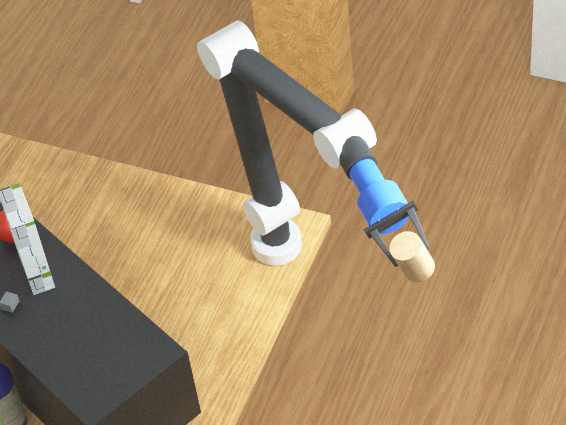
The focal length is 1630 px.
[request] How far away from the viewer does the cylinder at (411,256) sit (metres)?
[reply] 2.43 metres
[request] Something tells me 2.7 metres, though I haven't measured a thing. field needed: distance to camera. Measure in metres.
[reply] 2.43 metres
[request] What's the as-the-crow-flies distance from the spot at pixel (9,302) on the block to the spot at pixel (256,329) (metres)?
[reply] 0.44 metres
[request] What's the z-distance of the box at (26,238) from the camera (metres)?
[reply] 2.62 metres
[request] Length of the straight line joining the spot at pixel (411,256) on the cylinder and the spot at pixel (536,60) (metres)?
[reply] 1.8 metres
